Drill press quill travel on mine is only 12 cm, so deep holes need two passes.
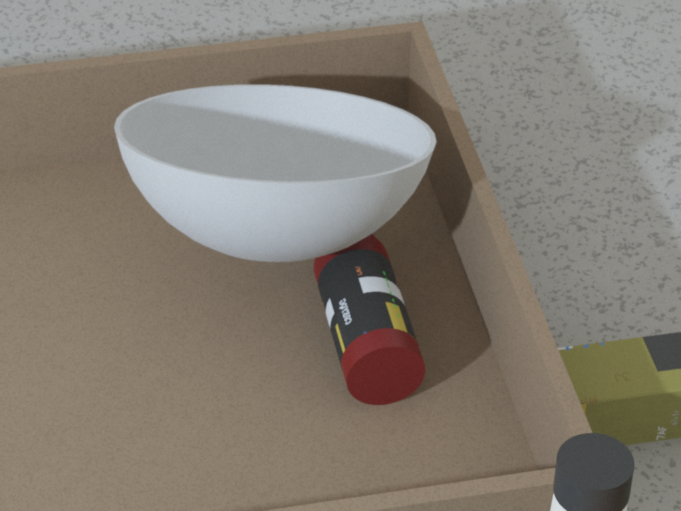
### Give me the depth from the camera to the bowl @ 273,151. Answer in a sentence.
I'd estimate 119 cm.

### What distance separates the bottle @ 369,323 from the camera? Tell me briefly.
About 108 cm from the camera.

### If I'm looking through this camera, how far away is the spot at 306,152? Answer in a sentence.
The camera is 119 cm from the spot at 306,152.

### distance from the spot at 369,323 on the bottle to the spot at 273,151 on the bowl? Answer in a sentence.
It comes to 16 cm.

